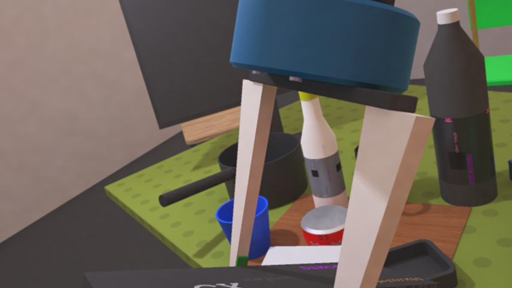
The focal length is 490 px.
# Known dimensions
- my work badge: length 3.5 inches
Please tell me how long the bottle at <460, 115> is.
about 12.4 inches
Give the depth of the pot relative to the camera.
about 35.9 inches
